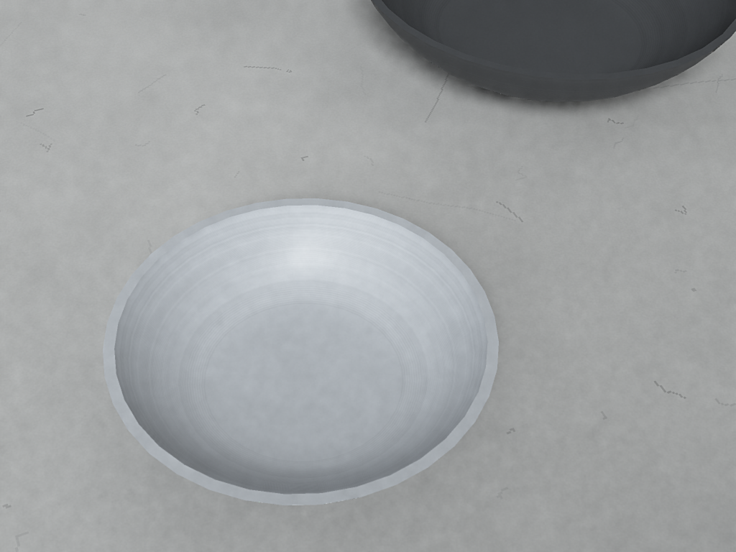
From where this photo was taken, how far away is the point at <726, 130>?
38.3 cm
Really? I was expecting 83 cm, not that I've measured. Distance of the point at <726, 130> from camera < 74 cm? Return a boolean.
True
